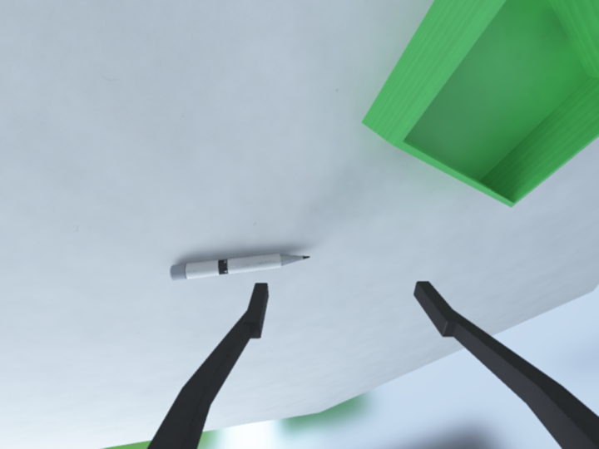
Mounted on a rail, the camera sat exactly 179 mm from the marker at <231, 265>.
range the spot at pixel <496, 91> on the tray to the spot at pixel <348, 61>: 105 mm
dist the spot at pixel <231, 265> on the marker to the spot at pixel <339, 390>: 820 mm
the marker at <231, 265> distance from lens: 179 mm
